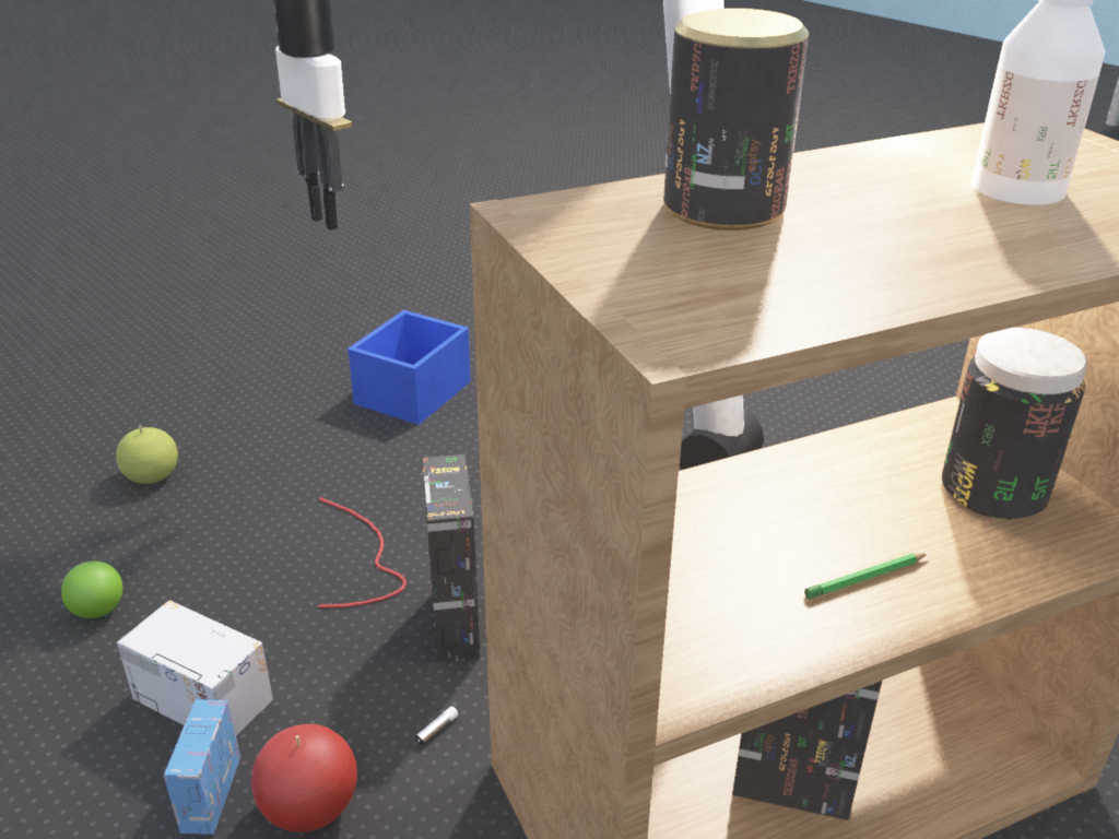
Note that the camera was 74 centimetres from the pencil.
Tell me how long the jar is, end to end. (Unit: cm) about 13.9 centimeters
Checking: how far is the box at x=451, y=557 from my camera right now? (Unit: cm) about 97.2 centimeters
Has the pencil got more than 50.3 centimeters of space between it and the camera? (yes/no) yes
